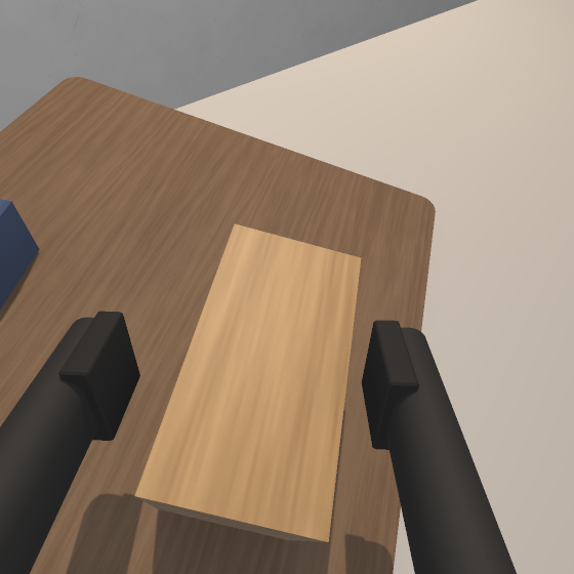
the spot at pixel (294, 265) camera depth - 13 cm
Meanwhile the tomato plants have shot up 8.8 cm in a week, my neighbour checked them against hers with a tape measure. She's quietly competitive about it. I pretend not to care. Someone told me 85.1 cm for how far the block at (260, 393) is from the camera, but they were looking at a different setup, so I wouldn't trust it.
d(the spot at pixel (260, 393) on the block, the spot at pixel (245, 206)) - 12.8 cm
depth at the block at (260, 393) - 10.5 cm
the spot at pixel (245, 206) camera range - 21.1 cm
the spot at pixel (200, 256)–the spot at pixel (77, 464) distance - 11.5 cm
